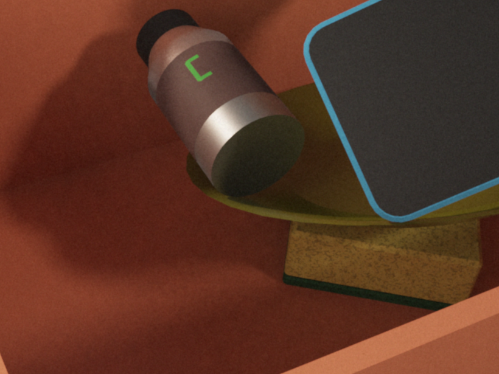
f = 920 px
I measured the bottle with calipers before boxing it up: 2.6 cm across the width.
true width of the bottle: 2.6 cm
